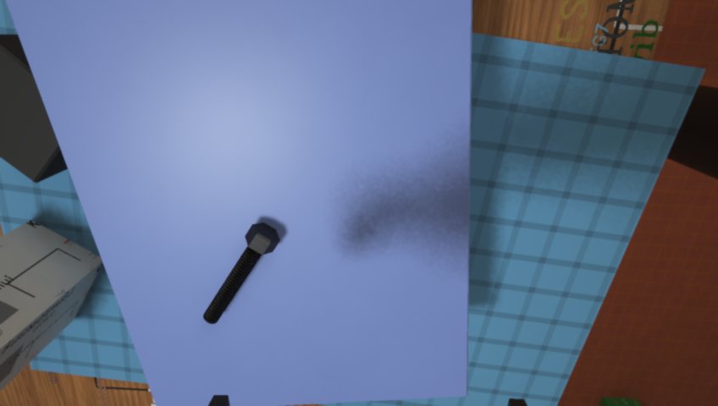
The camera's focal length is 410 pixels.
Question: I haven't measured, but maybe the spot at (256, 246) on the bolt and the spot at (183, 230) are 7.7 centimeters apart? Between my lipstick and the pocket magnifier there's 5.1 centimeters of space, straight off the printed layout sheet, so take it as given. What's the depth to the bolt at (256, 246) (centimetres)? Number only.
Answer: 18.1

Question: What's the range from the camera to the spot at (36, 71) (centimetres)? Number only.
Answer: 16.7

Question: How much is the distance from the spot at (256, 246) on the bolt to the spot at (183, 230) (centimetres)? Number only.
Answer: 4

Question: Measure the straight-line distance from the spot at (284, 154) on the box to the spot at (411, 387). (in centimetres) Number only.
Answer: 14.5

